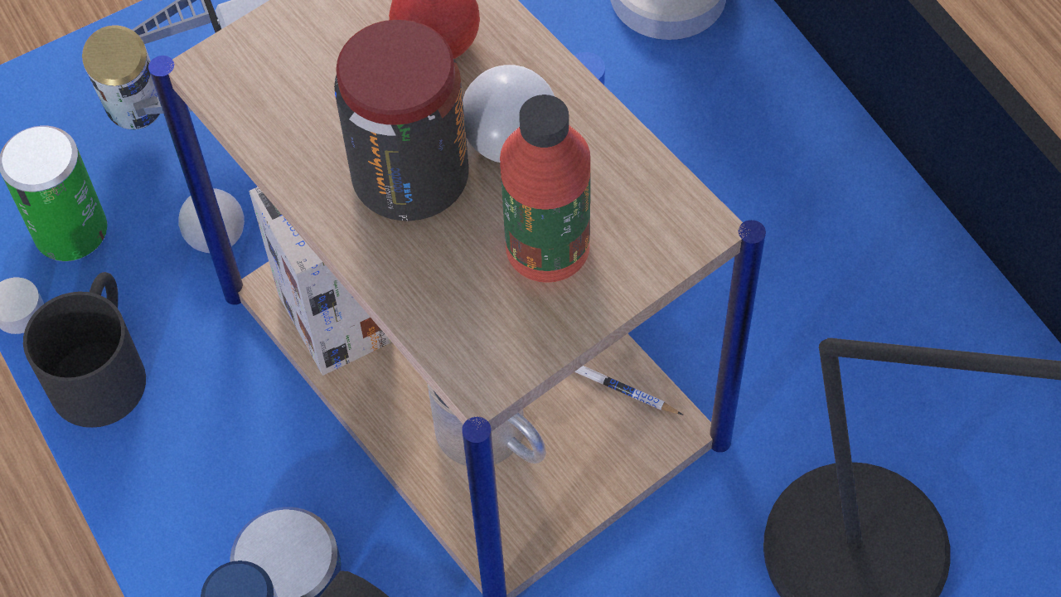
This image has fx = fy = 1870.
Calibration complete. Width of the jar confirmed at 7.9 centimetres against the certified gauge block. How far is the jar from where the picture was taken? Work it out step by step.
Real size ~ 7.9 cm (as stated)
Opposite edges: (342, 126), (464, 113)
Size in pixels = sqrt((464 - 342)**2 + (126 - 113)**2) = 123 px
Depth = focal length * real size / size in pixels = 1870 * 7.9 / 123 = 120.1 cm
